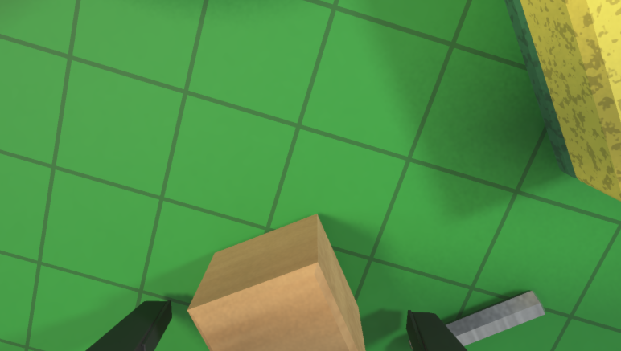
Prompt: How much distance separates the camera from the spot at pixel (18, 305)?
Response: The depth of the spot at pixel (18, 305) is 116 mm.

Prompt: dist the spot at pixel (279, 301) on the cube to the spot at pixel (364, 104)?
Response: Going straight from the spot at pixel (279, 301) on the cube to the spot at pixel (364, 104) covers 47 mm.

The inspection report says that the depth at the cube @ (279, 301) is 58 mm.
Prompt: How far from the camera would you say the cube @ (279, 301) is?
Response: In camera coordinates, the cube @ (279, 301) has a depth of 58 mm.

